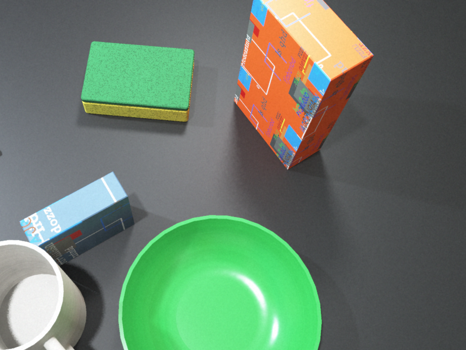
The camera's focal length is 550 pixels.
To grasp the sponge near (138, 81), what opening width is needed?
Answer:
7.5 cm
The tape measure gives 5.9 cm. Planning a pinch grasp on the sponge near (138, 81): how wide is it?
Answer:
5.9 cm
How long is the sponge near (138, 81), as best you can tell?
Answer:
8.5 cm
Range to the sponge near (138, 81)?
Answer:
43.4 cm
